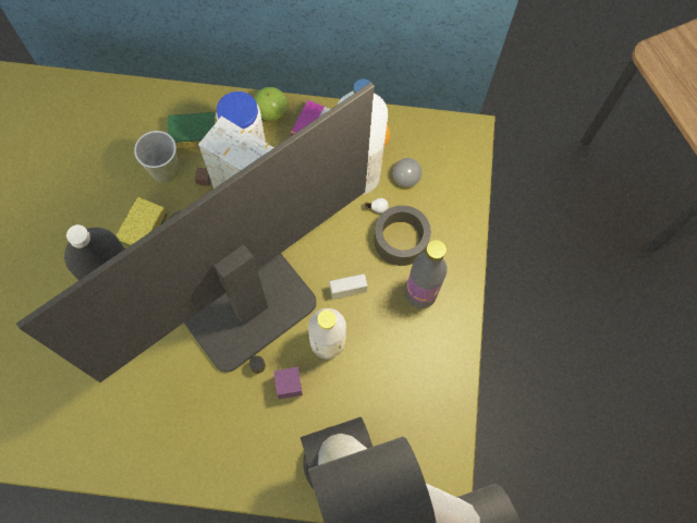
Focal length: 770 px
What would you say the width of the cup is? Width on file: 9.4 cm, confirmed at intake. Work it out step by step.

Real size = 9.4 cm (your figure)
So the width is 9.4 cm.
